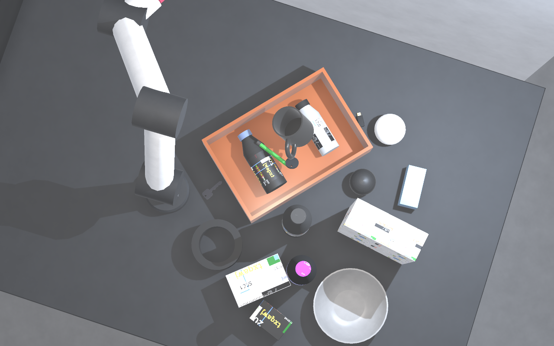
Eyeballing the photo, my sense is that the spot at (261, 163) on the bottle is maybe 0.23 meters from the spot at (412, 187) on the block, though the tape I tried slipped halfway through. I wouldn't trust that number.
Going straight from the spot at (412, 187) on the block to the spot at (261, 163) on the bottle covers 0.32 meters.
